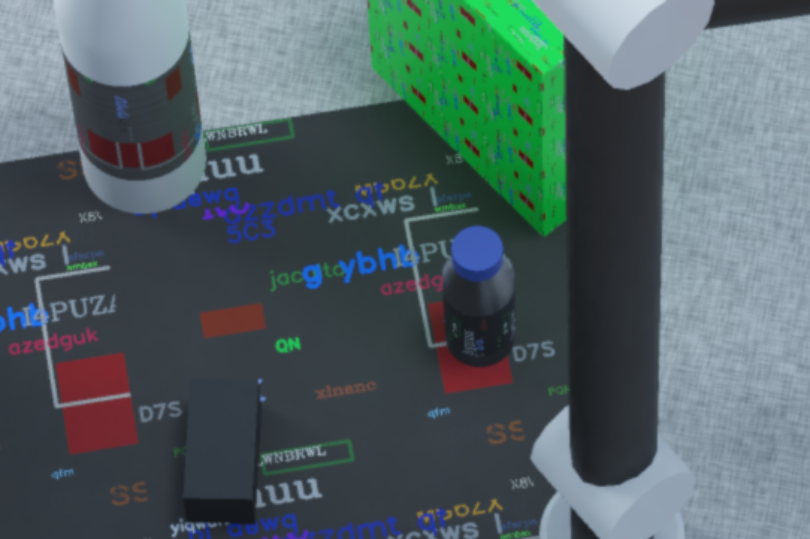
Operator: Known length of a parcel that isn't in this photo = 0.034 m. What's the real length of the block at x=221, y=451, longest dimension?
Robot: 0.09 m or so.
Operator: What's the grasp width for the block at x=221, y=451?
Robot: It measures about 0.04 m.
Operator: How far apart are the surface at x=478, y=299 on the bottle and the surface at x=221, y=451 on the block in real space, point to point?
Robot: roughly 0.18 m
